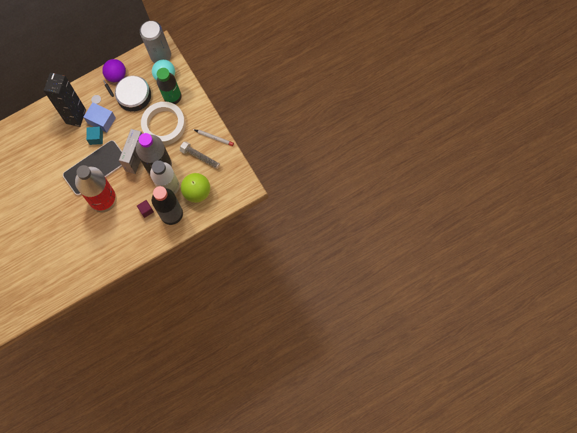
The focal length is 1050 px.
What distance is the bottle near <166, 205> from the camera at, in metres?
2.37 metres
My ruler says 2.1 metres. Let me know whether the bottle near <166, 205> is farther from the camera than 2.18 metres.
No
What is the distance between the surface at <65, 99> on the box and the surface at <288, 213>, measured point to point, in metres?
0.84 metres
